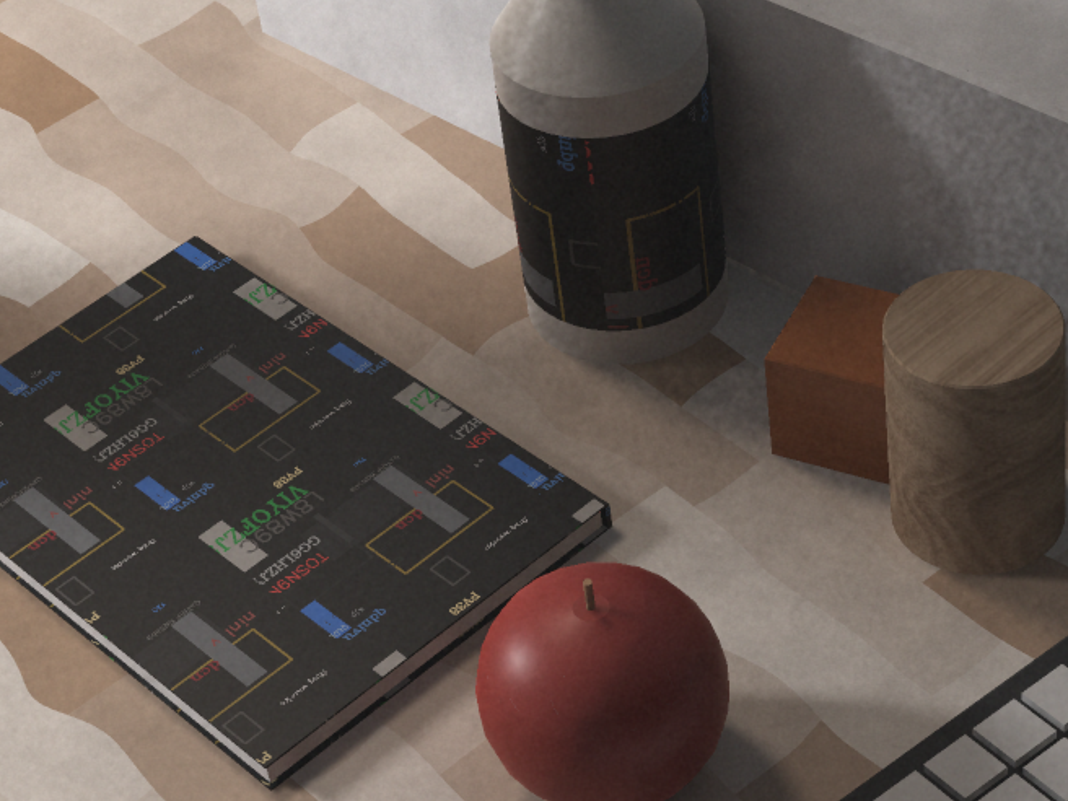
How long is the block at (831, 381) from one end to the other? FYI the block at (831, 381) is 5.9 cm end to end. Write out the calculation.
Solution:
Real span = 5.9 cm (your figure)
No estimate is needed, so the answer is 5.9 cm.
